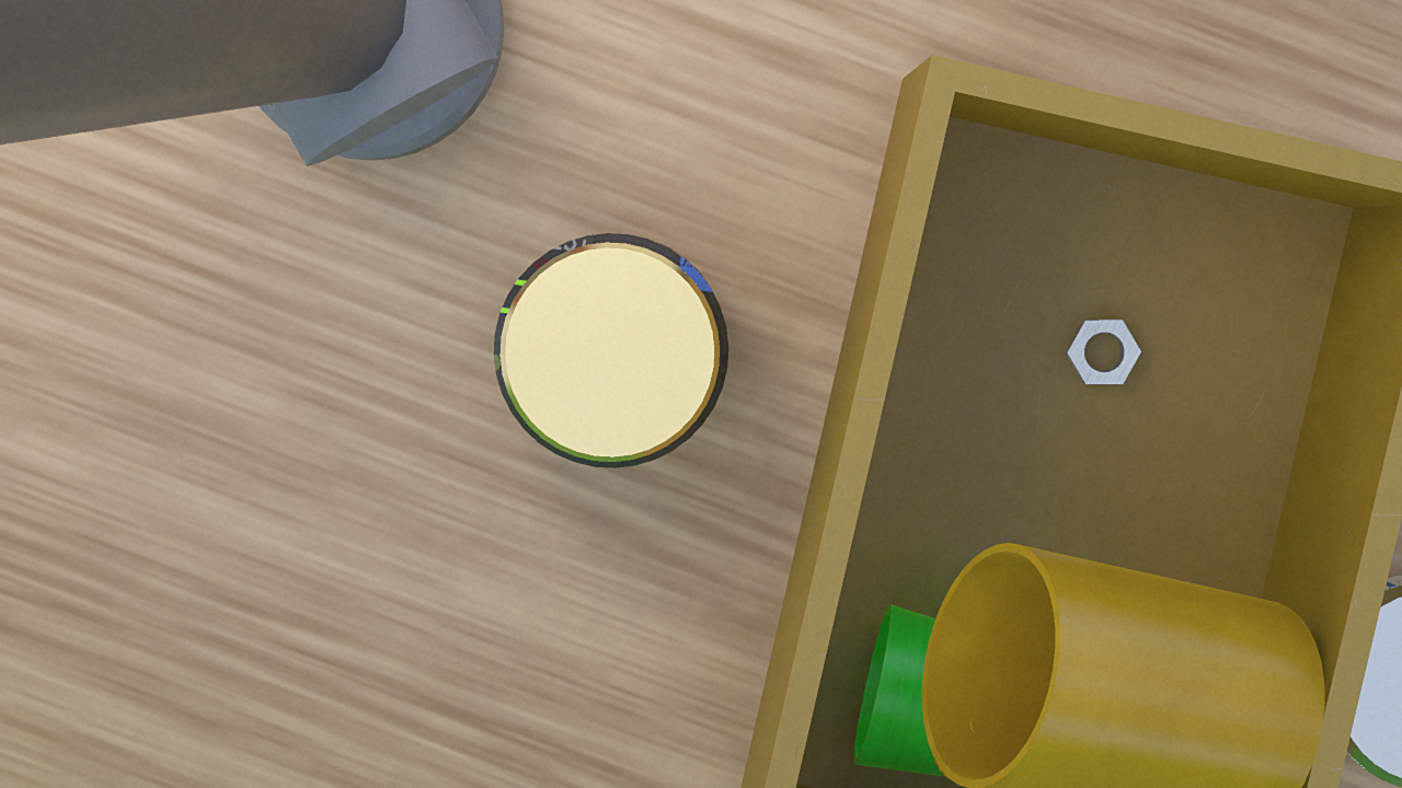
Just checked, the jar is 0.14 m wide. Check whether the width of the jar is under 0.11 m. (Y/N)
N

